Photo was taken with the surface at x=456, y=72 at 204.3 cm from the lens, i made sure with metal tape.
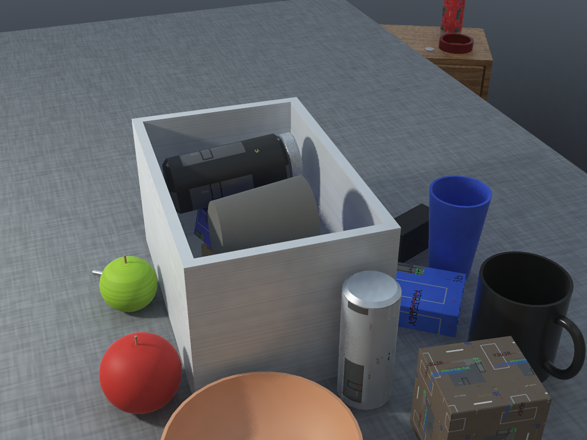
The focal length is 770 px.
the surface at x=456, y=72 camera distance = 204.3 cm.
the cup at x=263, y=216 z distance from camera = 70.4 cm.
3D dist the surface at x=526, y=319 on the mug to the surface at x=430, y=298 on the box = 13.6 cm.
